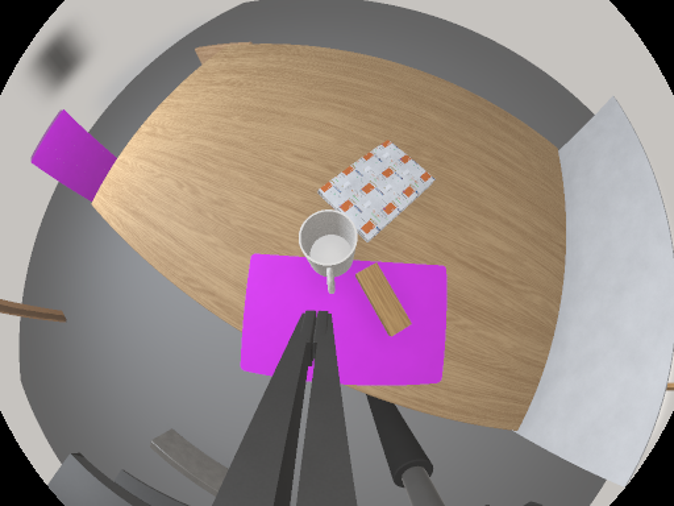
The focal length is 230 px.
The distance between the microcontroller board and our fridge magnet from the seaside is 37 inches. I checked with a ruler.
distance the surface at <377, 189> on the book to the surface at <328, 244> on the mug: 6 inches
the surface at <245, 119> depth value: 22 inches
